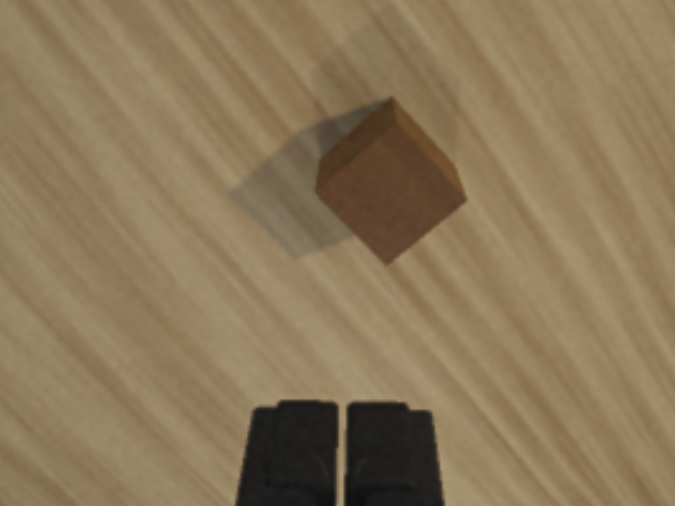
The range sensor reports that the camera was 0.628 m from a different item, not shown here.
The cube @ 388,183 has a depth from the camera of 0.193 m.
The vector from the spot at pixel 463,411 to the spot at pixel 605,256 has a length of 0.07 m.
